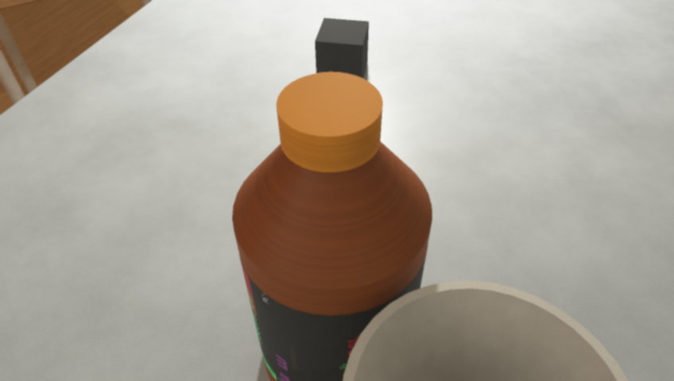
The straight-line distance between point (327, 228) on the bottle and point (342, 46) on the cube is 9.8 in.
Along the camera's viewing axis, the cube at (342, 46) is 14.9 in out.
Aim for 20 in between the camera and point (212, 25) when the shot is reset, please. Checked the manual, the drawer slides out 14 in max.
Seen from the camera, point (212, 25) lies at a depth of 18.3 in.
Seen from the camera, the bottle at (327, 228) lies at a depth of 6.1 in.
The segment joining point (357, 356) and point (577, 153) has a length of 10 in.
